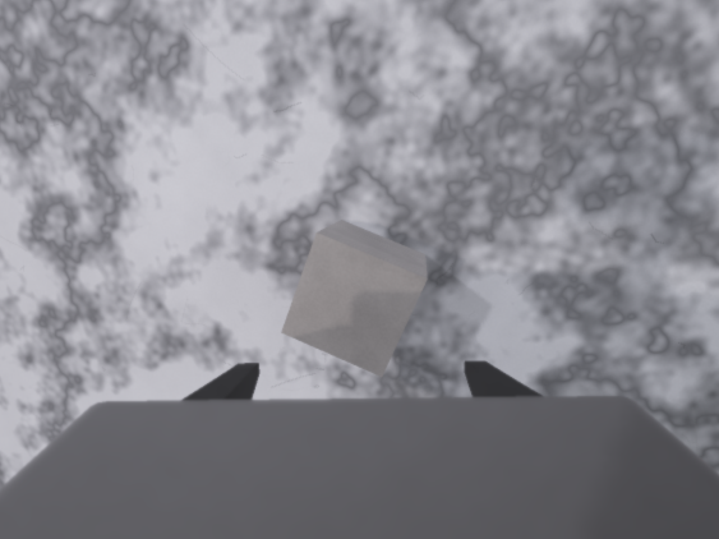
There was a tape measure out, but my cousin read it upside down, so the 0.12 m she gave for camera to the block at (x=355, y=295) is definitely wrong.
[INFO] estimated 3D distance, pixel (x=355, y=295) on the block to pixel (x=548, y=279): 0.094 m
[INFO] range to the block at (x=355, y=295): 0.133 m
